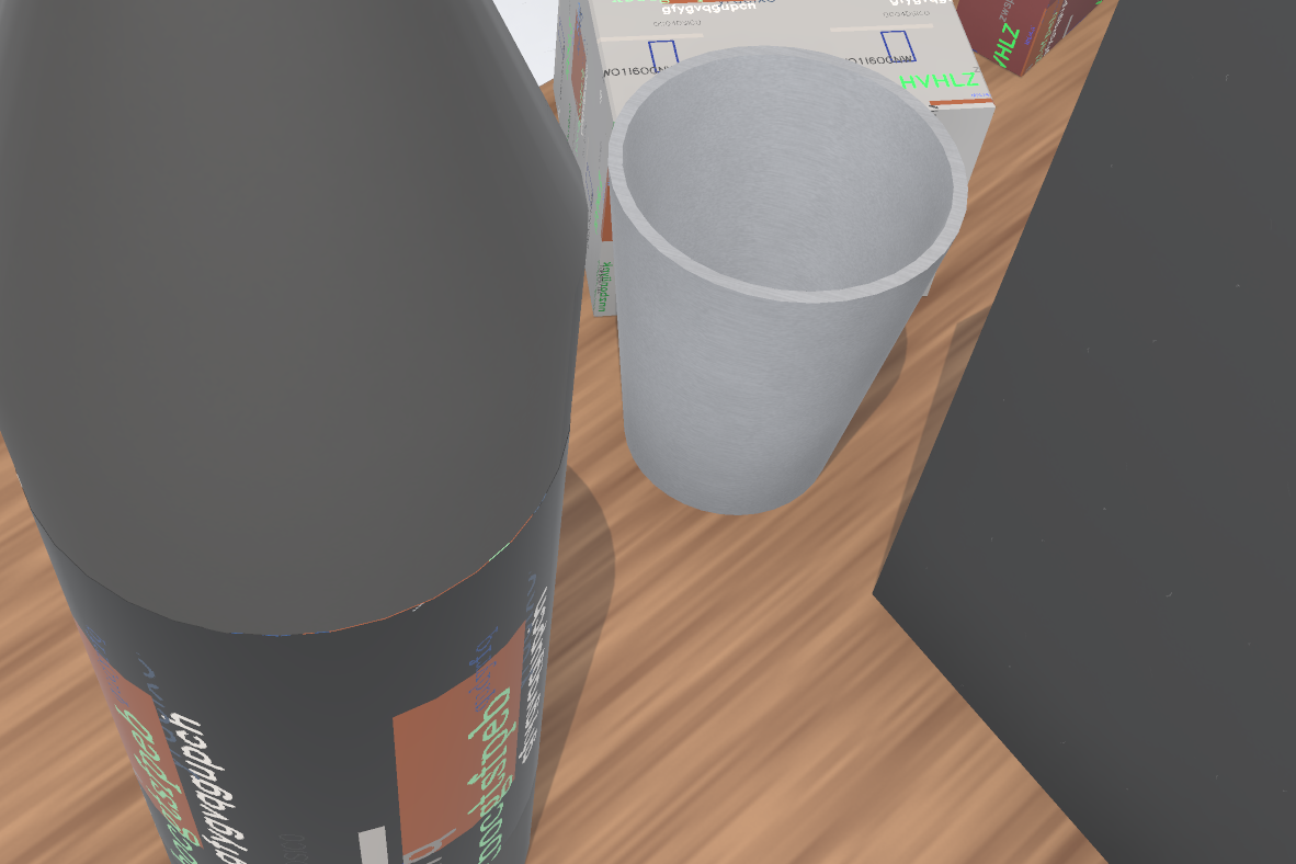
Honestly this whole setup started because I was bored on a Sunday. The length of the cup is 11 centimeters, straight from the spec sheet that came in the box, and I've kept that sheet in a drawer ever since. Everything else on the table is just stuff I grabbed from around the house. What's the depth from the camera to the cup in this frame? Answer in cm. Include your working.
True size ≈ 11.0 cm (from the question)
Edges: (630, 449), (852, 61)
Size in pixels = √((852 − 630)² + (449 − 61)²) = 447 px
Focal length ≈ 1590 px
Depth = focal length × true size ÷ size in pixels = 1590 × 11.0 ÷ 447 = 39.1 cm
